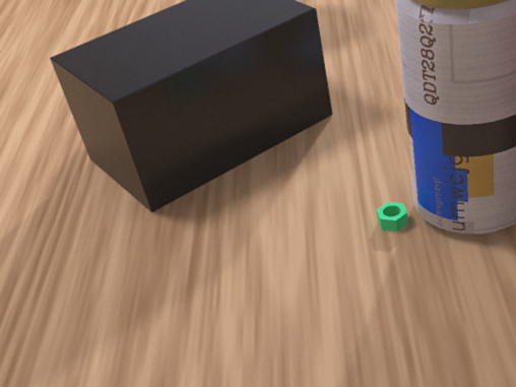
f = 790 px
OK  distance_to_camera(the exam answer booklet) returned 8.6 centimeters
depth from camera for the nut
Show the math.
Real size ~ 1.7 cm
Endpoints: (377, 216), (406, 216)
Size in pixels = 406 - 377 = 29 px
Distance from the camera = focal length * real size / size in pixels = 790 * 1.7 / 29 = 46.3 cm
